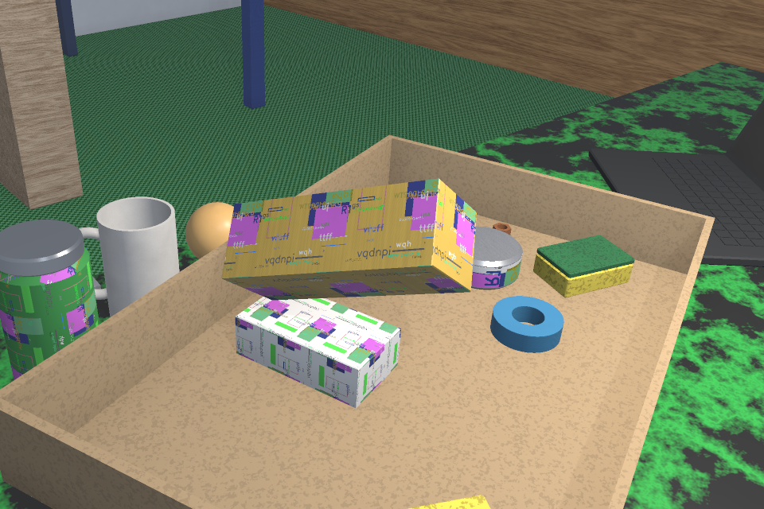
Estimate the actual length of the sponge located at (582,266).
10.1 cm
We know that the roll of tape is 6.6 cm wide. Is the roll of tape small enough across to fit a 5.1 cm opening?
no
